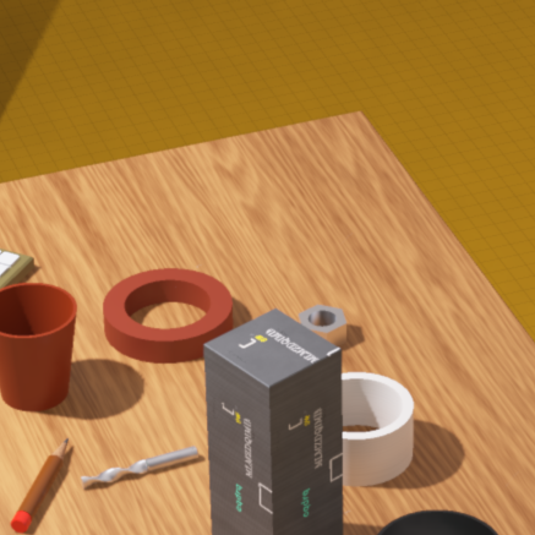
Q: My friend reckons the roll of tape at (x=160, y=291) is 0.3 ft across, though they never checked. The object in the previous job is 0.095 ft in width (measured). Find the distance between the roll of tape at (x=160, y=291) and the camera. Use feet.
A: That's 8.6 ft.
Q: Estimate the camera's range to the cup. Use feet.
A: Close to 8 ft.
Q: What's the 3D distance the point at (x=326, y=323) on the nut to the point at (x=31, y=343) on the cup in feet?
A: That's roughly 0.9 ft.
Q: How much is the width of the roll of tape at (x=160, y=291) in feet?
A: I'd estimate 0.4 ft.
